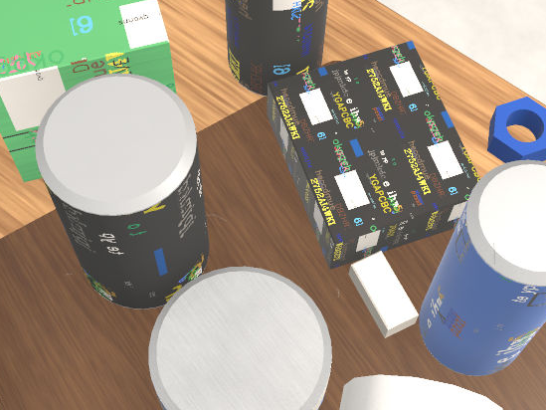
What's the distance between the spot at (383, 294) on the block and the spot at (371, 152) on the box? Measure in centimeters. 7.1
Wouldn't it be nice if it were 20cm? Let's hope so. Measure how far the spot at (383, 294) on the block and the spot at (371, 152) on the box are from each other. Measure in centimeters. 7.1
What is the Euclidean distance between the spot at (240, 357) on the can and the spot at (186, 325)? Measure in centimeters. 2.9
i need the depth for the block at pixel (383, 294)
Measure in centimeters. 49.4
